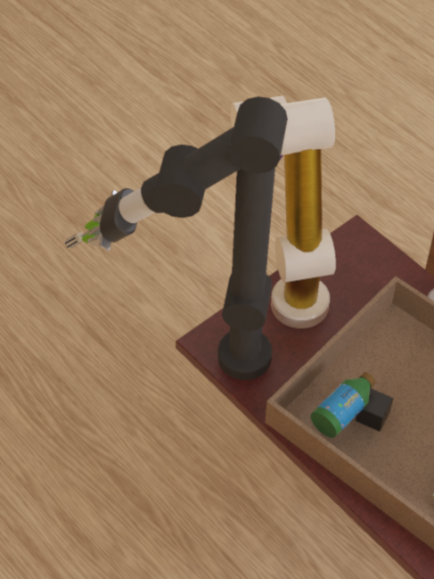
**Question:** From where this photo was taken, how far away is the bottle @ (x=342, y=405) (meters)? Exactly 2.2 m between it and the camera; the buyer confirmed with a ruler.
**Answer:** The depth is 2.2 m.

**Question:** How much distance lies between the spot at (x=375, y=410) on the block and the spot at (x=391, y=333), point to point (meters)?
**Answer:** Straight line: 0.23 m.

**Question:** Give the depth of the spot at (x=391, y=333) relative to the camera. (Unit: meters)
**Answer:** 2.43 m from the camera.

